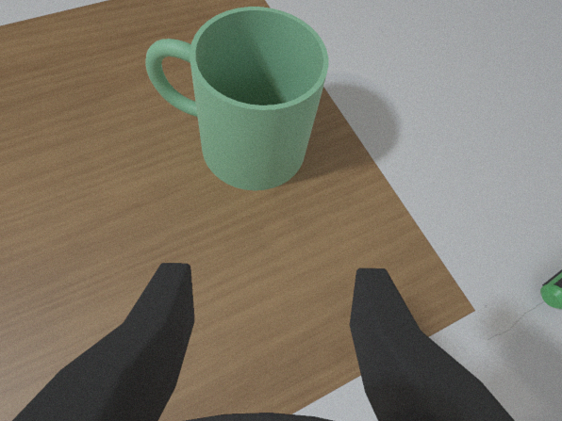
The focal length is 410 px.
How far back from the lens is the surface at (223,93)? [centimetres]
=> 29.2 centimeters
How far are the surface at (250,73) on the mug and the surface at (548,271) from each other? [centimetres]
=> 24.5 centimeters
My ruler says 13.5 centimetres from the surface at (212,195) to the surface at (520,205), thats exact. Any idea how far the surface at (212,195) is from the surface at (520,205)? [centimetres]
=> 13.5 centimeters
